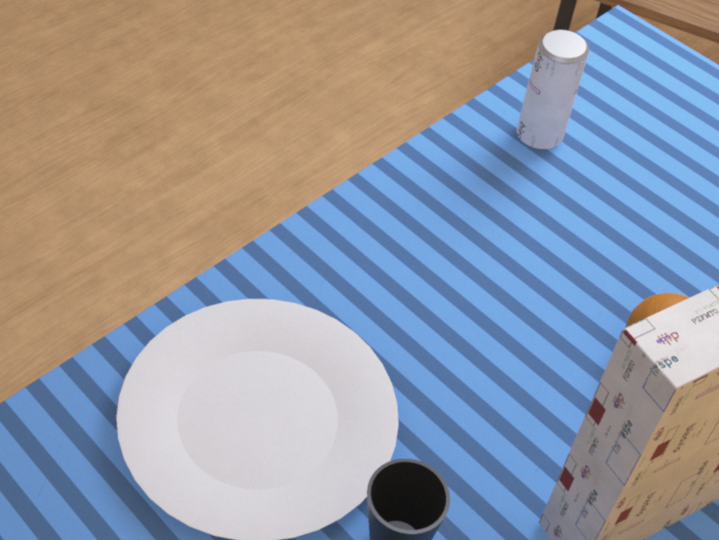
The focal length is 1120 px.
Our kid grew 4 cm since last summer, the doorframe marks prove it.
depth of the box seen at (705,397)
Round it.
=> 79 cm
